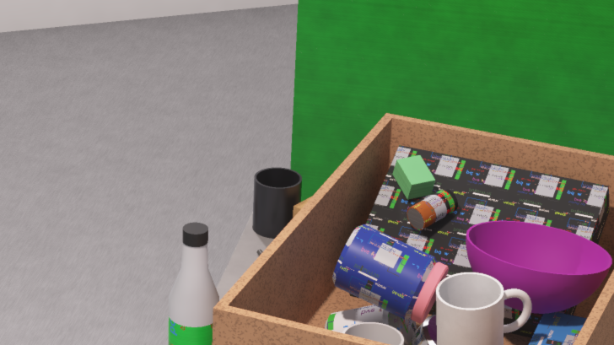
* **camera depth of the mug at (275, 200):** 2.67 meters
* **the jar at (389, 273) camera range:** 2.28 meters
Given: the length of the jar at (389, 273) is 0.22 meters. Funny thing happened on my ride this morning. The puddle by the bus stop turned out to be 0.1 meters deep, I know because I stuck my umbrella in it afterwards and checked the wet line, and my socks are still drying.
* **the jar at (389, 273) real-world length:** 0.22 meters
